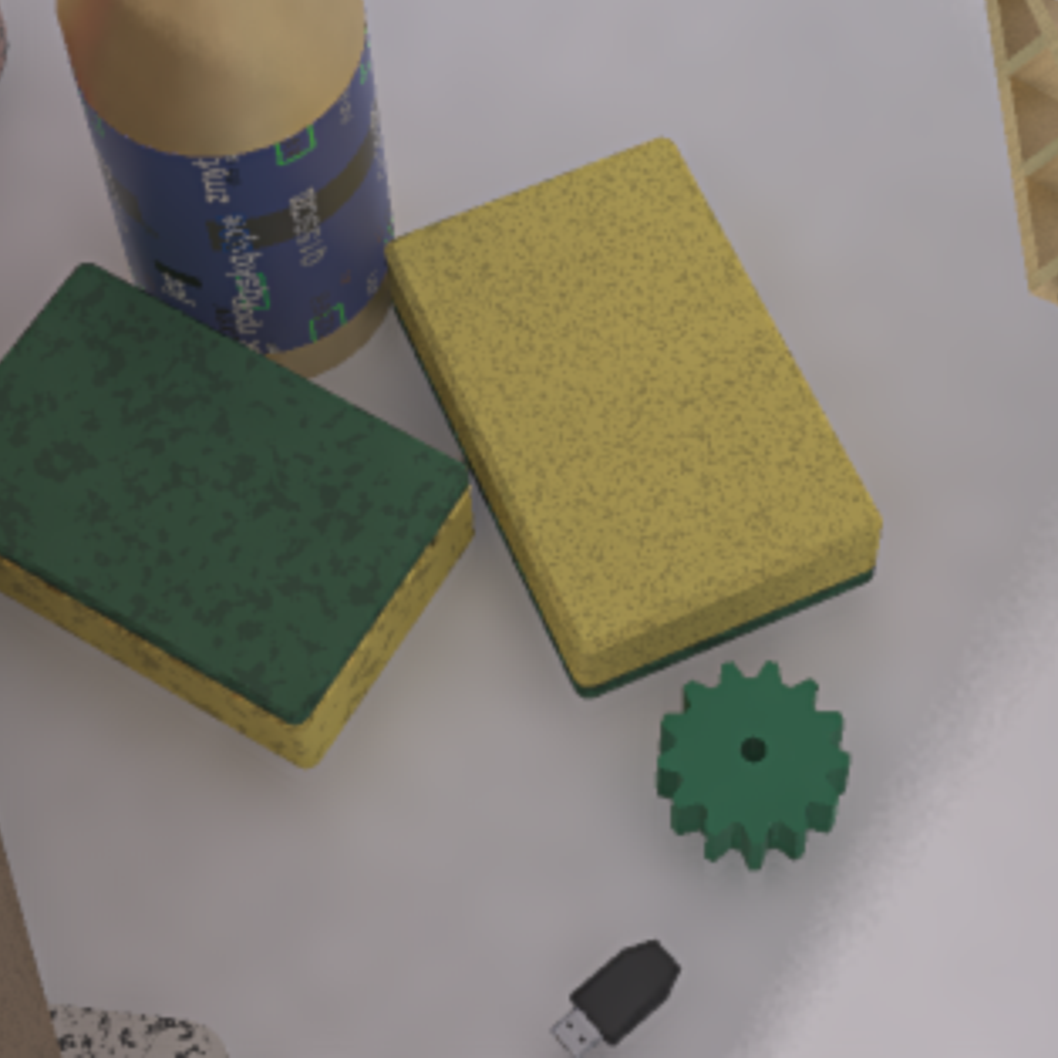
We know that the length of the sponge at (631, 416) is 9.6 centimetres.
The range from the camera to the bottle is 47.9 centimetres.
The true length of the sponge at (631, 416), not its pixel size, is 9.6 centimetres.
